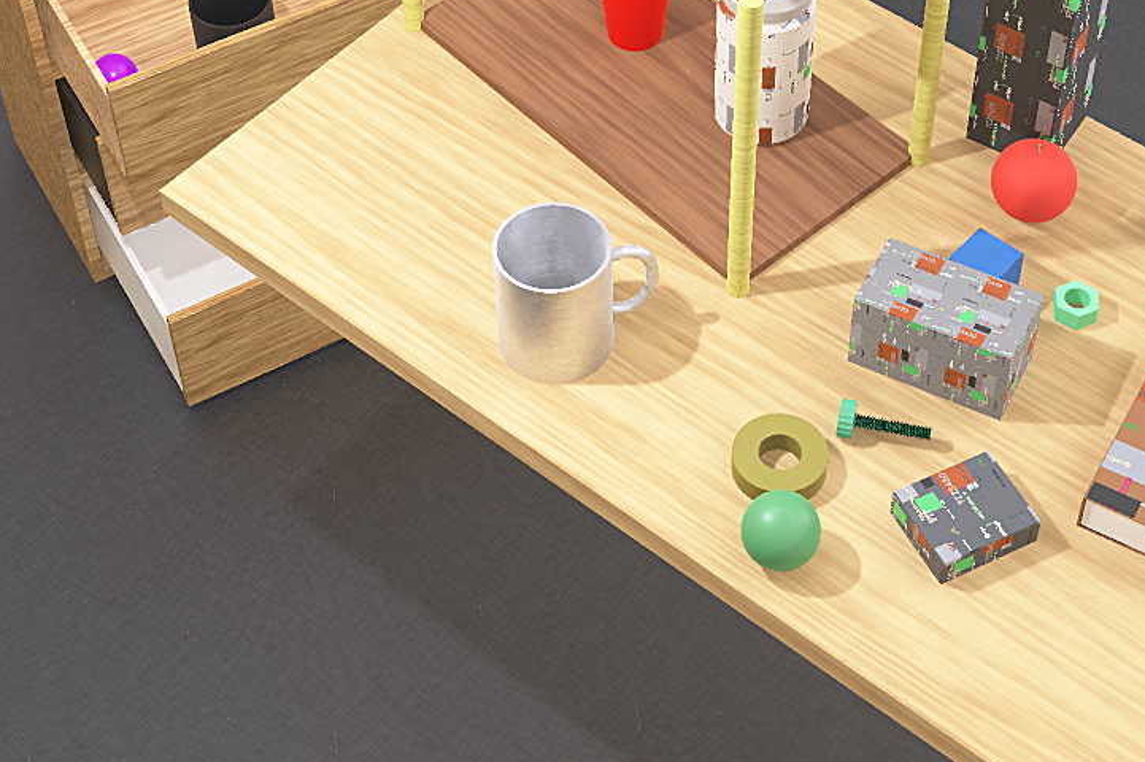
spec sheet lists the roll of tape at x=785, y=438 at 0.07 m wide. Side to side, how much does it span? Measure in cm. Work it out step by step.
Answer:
Real span: about 7.0 cm (from the question)
No estimate is needed, so the answer is 7.0 cm.
